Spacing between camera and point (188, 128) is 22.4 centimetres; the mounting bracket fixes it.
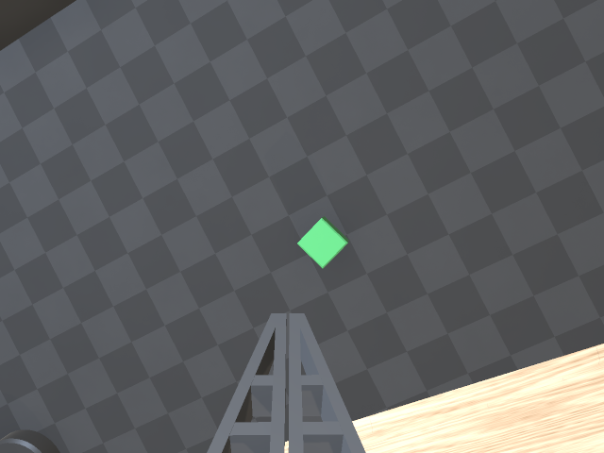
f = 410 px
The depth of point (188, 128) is 22.4 centimetres.
